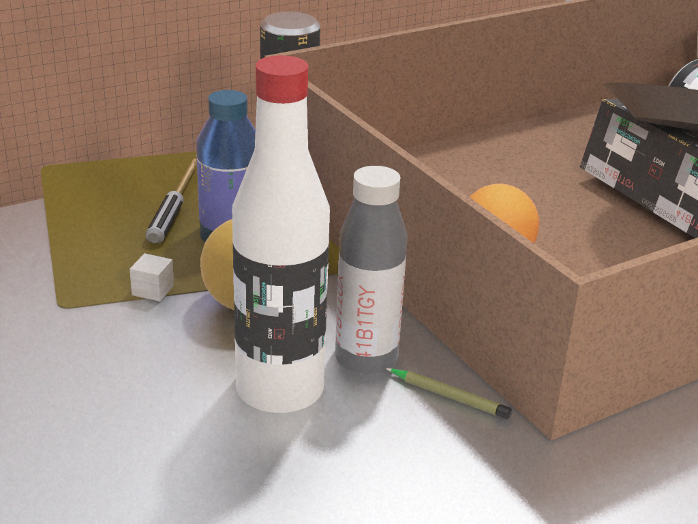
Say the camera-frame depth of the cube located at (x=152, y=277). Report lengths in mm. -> 809 mm
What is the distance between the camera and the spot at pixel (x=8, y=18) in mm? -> 1180 mm
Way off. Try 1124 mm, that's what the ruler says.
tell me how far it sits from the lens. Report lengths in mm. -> 1124 mm
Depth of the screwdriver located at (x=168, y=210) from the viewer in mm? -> 861 mm
